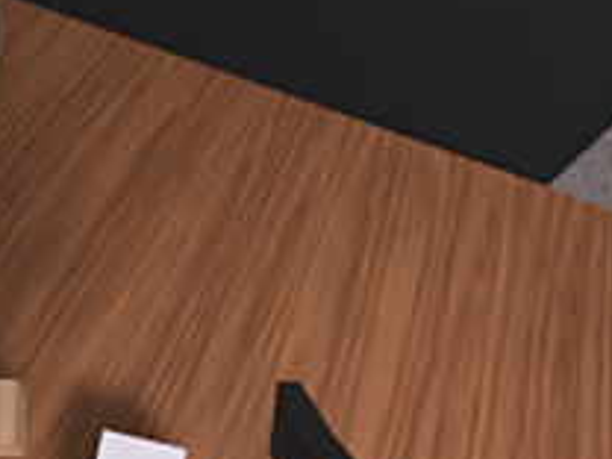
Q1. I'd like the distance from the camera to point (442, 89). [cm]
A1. 66.3 cm

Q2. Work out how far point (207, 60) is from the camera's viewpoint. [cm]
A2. 70.7 cm

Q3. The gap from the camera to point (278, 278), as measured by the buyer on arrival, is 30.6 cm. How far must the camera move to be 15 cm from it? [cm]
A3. 15.6 cm

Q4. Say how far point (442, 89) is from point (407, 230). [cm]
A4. 36.4 cm

